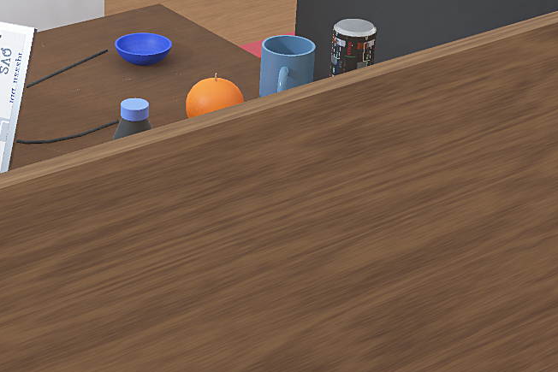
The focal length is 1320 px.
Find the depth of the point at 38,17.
I'd estimate 212.4 centimetres.
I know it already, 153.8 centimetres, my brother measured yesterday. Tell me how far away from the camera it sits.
153.8 centimetres, as you mentioned.
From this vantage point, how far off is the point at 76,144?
116.4 centimetres from the camera.
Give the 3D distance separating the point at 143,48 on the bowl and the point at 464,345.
Straight line: 51.7 centimetres.
